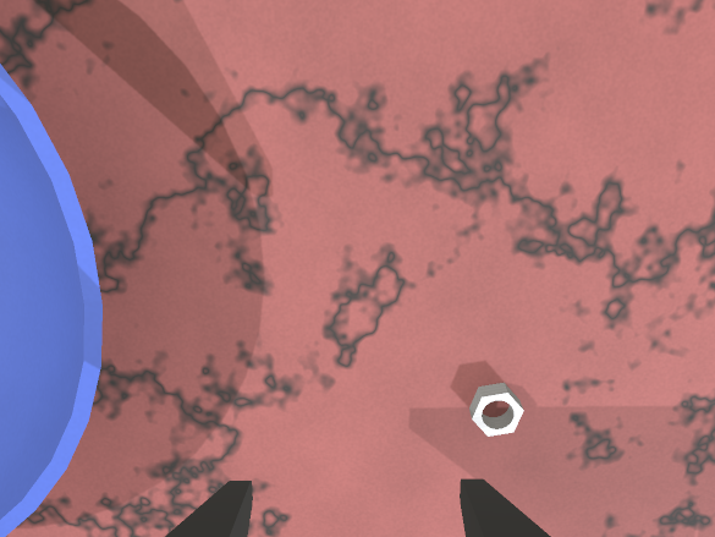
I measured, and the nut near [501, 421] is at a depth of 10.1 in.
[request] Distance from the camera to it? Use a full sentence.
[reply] The camera depth at the nut near [501, 421] is 10.1 in.
